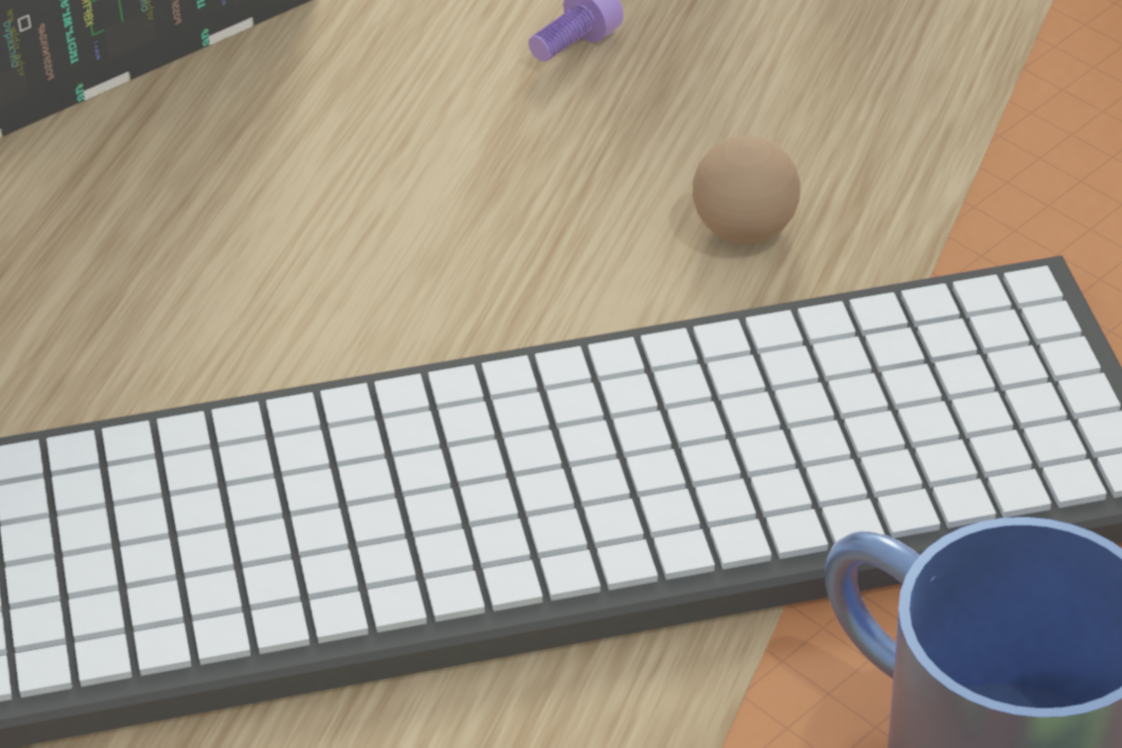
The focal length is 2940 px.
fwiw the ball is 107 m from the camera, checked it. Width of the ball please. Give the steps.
107 m can't be right, so I'll go by the picture.
Distance ≈ 107.0 cm
Edges: (693, 189), (799, 189)
Span in the image = 799 - 693 = 106 px
True span = distance · span in the image / focal length = 107.0 · 106 / 2940 = 3.9 cm
